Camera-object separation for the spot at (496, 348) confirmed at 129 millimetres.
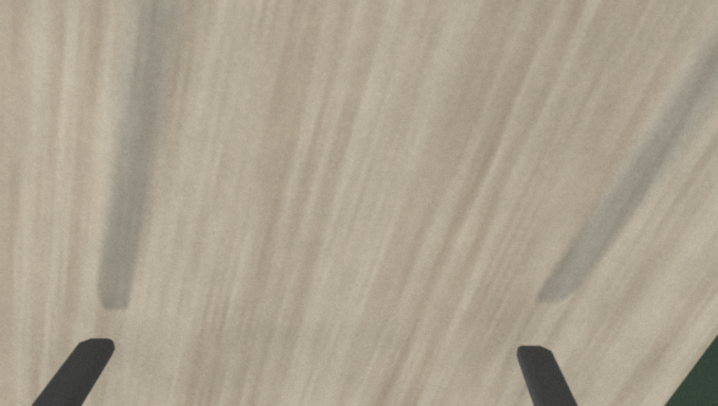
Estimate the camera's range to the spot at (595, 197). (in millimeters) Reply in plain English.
The spot at (595, 197) is at a depth of 111 millimetres.

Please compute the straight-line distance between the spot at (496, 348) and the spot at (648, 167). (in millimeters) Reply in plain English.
Straight-line distance, the spot at (496, 348) to the spot at (648, 167): 52 millimetres.

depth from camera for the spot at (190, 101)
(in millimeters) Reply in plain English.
The spot at (190, 101) is at a depth of 102 millimetres.

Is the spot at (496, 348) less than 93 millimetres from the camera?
No

